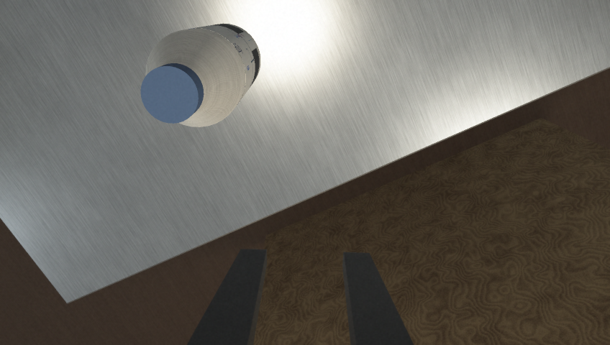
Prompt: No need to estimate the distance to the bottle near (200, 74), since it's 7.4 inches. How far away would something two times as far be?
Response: 14.8 inches

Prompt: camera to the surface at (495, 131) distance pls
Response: 35.9 inches

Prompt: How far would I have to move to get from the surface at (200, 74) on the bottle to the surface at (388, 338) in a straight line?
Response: 5.9 inches

